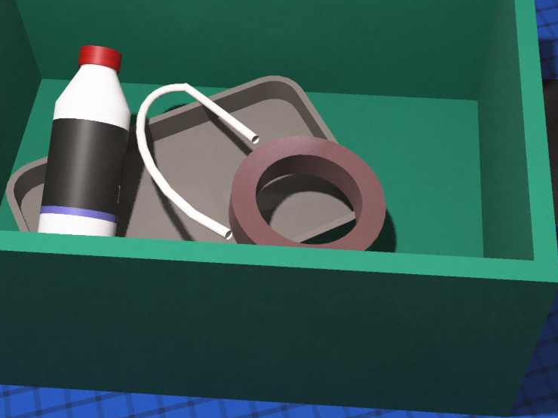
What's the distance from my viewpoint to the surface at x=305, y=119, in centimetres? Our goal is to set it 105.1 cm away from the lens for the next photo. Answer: 77.4 cm
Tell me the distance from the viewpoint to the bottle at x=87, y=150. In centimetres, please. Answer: 67 cm
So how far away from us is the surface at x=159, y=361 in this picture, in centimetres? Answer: 61.5 cm
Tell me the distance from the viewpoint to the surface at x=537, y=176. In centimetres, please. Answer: 54.4 cm
